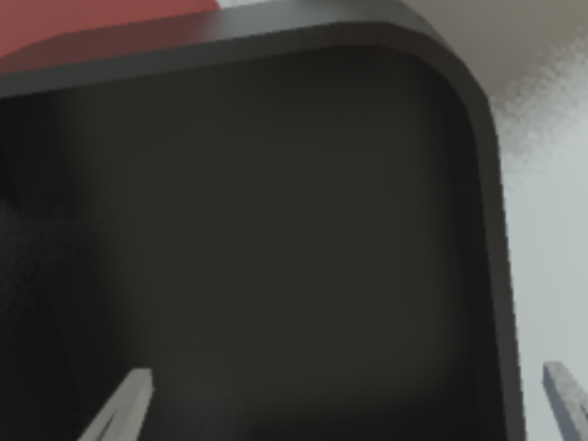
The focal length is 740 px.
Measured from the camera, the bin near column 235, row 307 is 29.5cm away.
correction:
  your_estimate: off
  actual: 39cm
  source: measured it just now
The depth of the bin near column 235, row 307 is 39cm.
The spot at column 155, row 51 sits 24.6cm from the camera.
